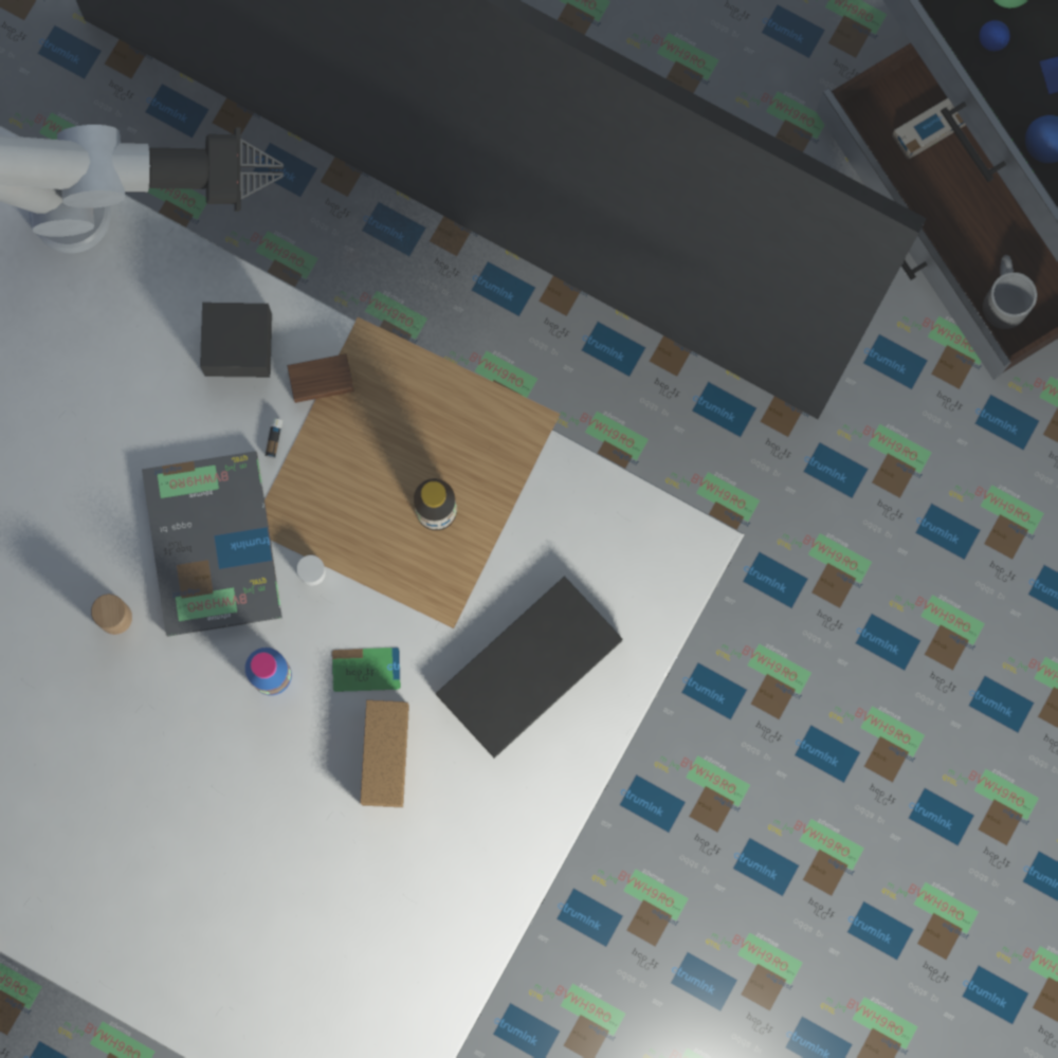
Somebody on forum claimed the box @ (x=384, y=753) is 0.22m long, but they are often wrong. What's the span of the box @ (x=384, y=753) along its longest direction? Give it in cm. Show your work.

Distance ≈ 364.8 cm
Endpoints: (381, 806), (387, 701)
Apparent size = √((387 − 381)² + (806 − 701)²) = 105 px
Focal length ≈ 2930 px
True size = distance × apparent size / focal length = 364.8 × 105 / 2930 = 13.1 cm
